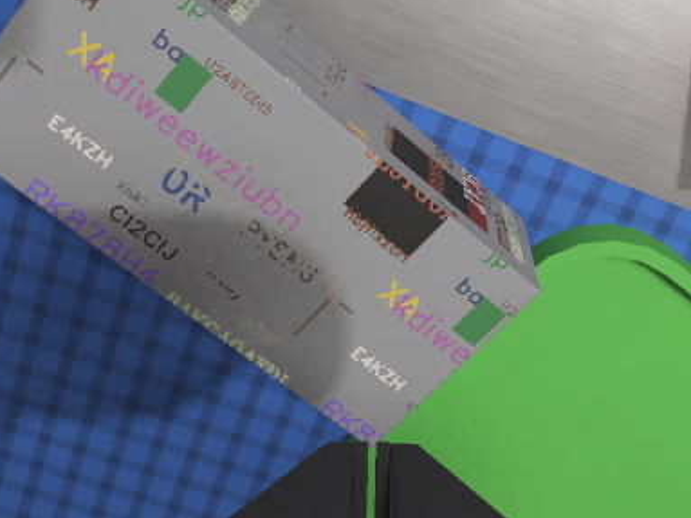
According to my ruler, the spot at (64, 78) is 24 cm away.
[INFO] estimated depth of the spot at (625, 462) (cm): 34.2
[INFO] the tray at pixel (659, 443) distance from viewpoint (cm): 33.7
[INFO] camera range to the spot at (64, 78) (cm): 24
